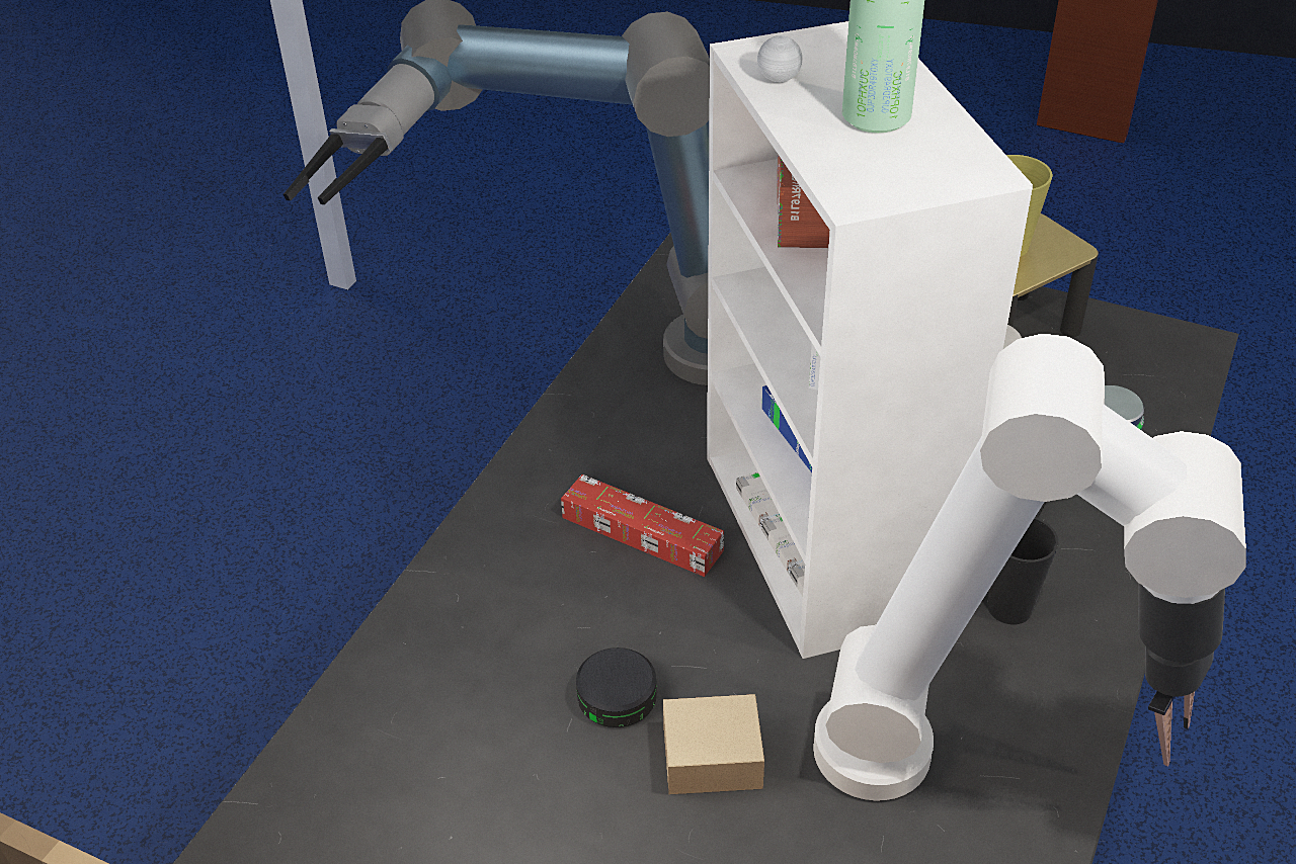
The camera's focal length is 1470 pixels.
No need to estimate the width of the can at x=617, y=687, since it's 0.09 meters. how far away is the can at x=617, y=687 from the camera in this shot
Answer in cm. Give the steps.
Actual span = 9.0 cm (your figure)
Endpoints: (576, 687), (656, 687)
Apparent span = 656 - 576 = 80 px
Depth = focal length * actual span / apparent span = 1470 * 9.0 / 80 = 165.4 cm
